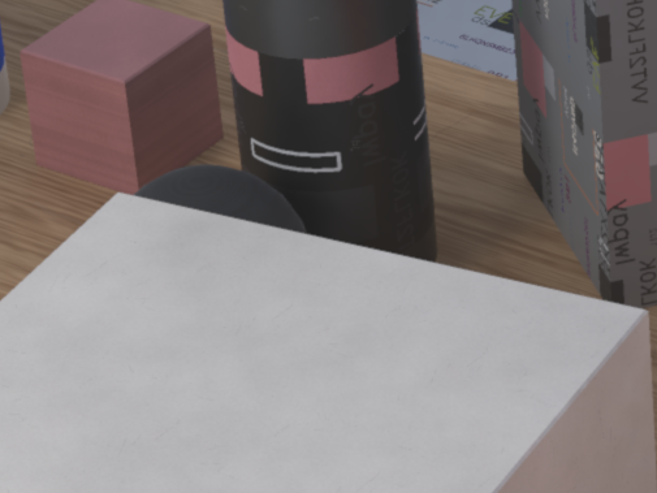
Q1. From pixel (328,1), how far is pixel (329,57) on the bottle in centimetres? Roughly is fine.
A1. 2

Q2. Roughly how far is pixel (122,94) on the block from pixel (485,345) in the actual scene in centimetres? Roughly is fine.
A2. 26

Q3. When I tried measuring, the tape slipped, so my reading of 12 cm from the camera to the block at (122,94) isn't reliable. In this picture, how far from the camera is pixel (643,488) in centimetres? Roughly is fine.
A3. 109

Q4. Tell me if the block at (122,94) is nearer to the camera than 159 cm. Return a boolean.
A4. True

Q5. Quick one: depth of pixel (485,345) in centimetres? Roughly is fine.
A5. 106

